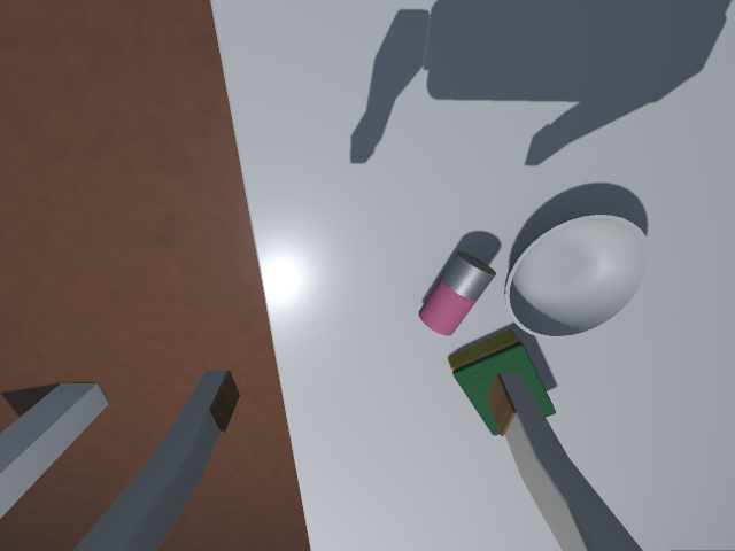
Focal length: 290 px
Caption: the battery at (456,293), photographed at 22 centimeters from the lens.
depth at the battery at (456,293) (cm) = 22
